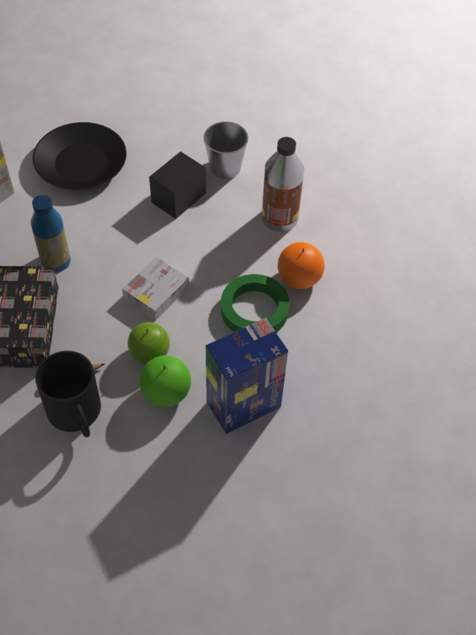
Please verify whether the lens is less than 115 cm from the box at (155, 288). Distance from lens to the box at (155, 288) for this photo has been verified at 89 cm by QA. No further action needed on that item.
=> yep
